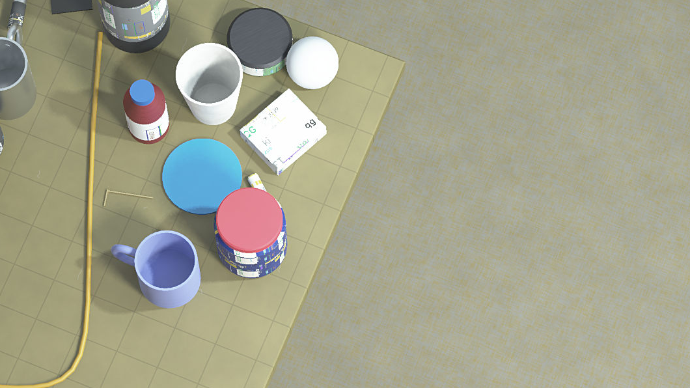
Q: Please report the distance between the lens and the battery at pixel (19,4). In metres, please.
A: 3.65 m
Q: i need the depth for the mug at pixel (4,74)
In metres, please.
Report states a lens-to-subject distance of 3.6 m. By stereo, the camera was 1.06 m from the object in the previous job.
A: 3.6 m
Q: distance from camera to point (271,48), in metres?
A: 3.58 m
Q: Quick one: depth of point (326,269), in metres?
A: 4.19 m
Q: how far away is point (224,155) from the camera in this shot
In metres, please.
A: 3.56 m
